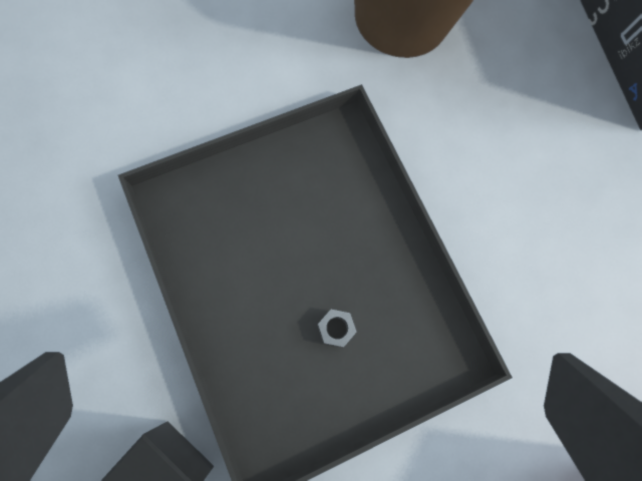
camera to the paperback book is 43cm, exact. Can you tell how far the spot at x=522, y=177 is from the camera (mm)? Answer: 256 millimeters
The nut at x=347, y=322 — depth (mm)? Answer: 220 millimeters
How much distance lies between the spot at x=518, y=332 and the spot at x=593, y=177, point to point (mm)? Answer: 99 millimeters
